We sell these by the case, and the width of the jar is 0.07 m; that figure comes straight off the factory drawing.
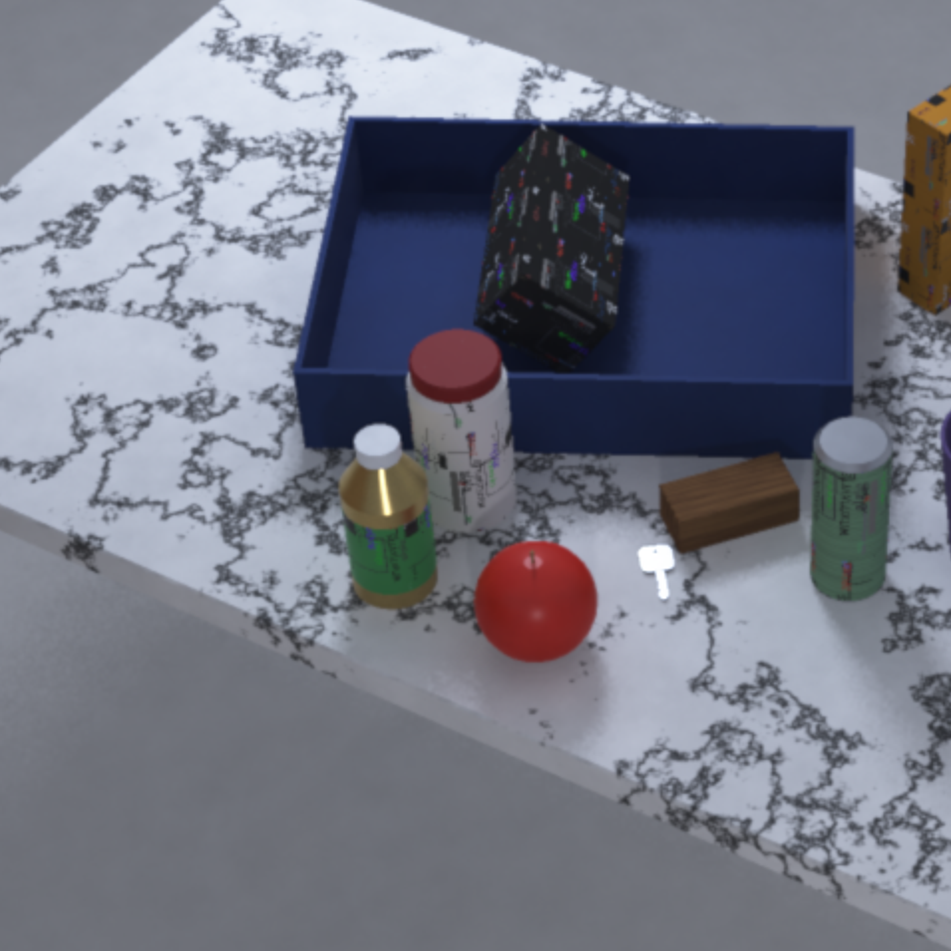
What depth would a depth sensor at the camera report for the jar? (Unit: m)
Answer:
1.94 m
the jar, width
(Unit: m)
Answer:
0.07 m
